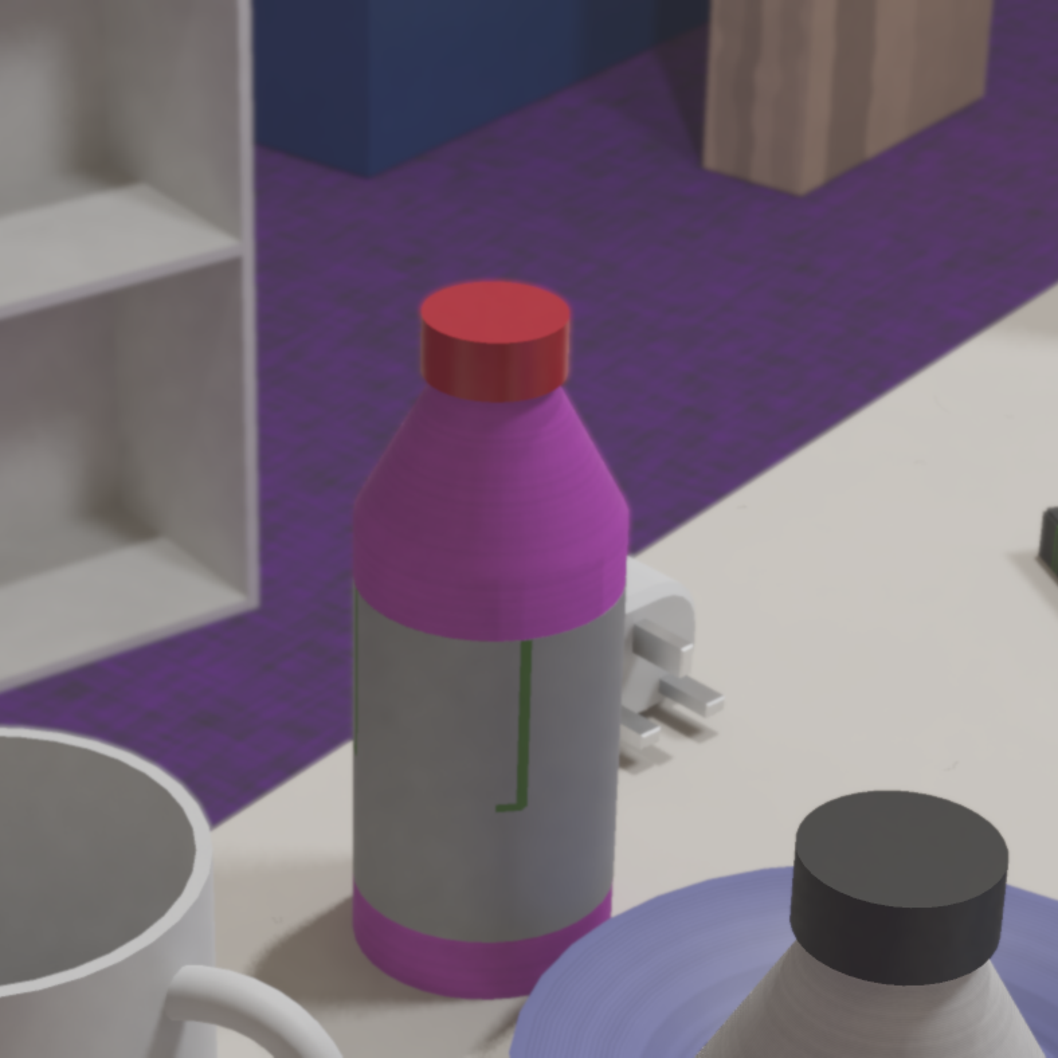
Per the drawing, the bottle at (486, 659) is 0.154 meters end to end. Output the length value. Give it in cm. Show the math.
Physical size ≈ 15.4 cm (from the question)
There's nothing to calculate: the length is 15.4 cm.
